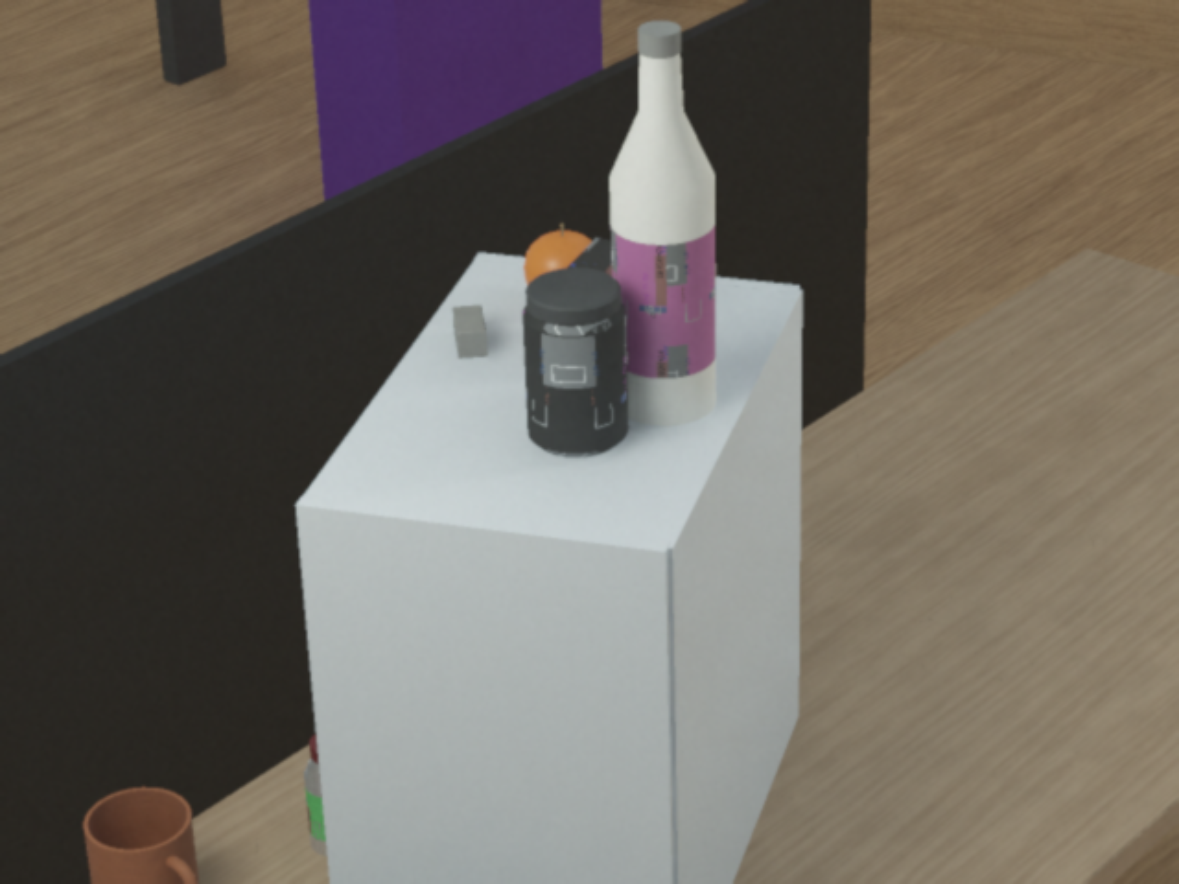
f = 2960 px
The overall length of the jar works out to 0.14 m.
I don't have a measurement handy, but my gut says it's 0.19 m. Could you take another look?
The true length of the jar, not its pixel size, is 0.14 m.
